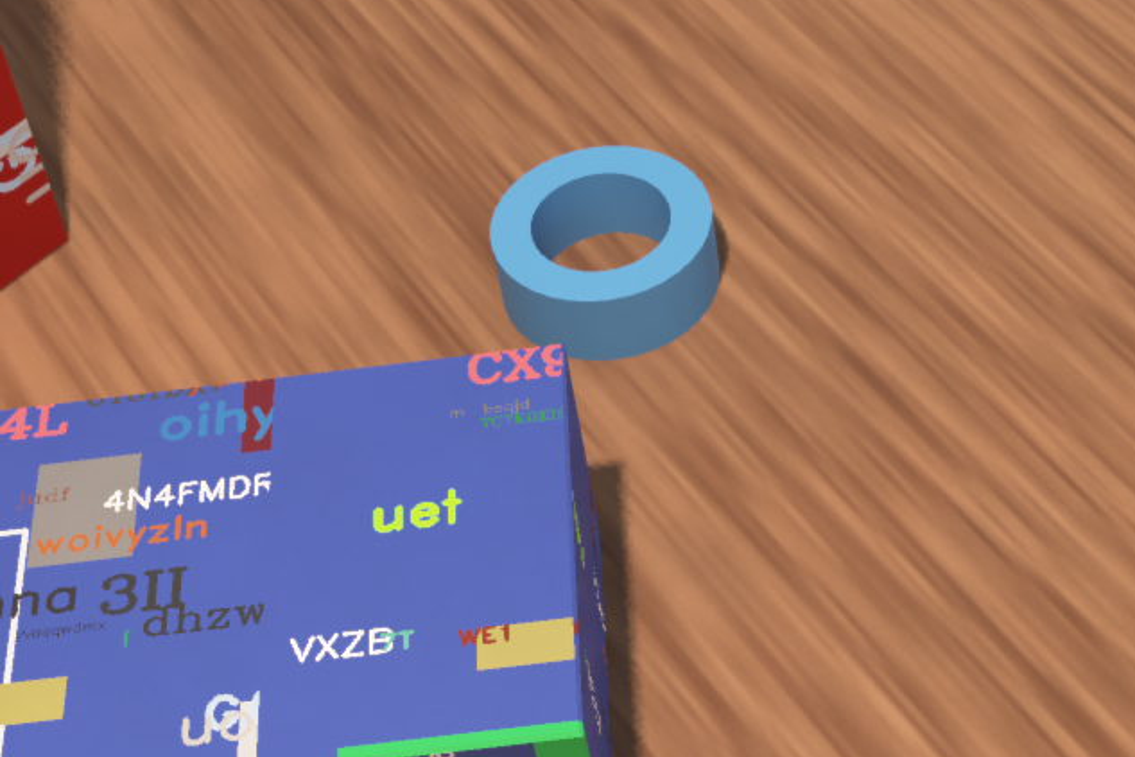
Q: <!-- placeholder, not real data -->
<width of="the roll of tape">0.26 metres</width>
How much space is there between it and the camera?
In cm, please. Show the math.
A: Physical span ~ 4.9 cm
Opposite edges: (499, 274), (713, 231)
Apparent span = sqrt((713 - 499)**2 + (274 - 231)**2) = 218 px
Focal length ~ 2950 px
Depth = focal length * physical span / apparent span = 2950 * 4.9 / 218 = 66.3 cm
